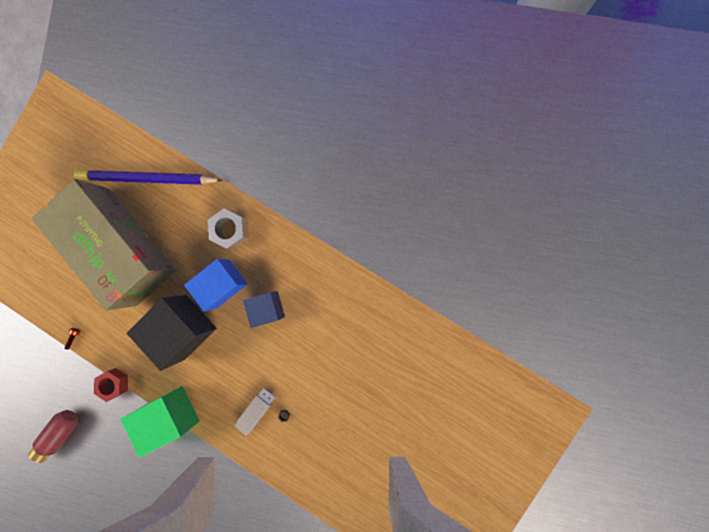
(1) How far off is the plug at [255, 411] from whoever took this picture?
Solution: Its depth is about 39.1 cm.
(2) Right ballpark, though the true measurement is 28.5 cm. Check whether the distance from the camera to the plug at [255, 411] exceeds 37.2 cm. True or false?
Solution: false
